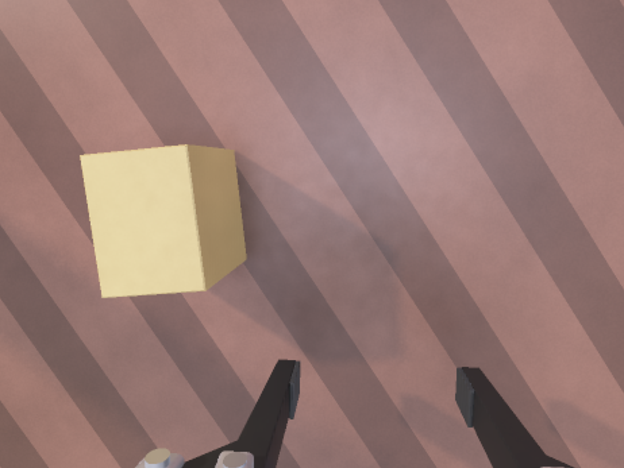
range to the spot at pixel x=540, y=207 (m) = 0.14
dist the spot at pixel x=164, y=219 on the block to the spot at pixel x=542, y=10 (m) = 0.14
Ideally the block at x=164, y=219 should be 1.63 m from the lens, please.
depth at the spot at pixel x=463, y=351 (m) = 0.15
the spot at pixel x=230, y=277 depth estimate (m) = 0.16
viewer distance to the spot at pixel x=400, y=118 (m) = 0.14
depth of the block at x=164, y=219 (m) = 0.12
